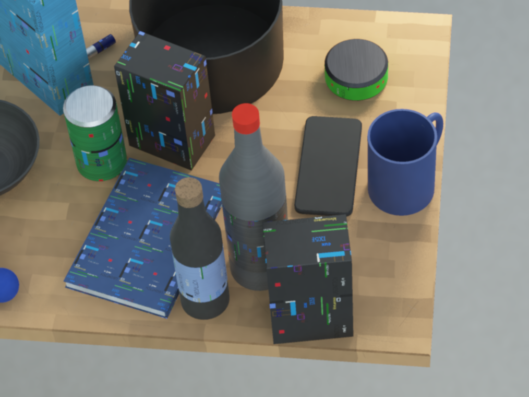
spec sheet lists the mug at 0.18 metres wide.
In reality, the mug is 0.18 metres wide.
